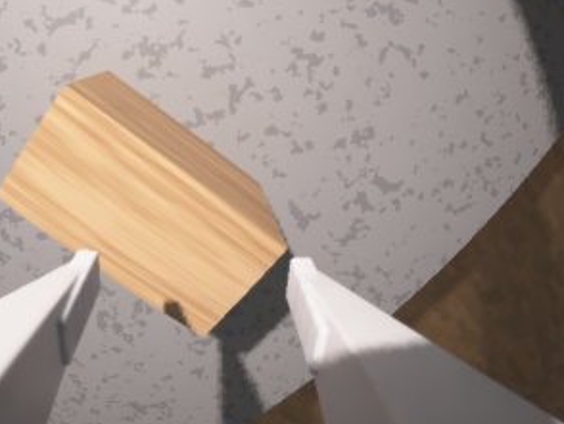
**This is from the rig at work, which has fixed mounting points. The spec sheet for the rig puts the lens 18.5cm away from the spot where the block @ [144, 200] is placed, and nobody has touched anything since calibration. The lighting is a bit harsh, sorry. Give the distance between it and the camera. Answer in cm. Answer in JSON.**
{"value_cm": 18.5}

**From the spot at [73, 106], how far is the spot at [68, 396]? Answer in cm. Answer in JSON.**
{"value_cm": 28}

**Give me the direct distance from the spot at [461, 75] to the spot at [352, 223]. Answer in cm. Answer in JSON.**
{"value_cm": 12.9}

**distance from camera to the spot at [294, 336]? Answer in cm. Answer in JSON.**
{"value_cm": 34.4}

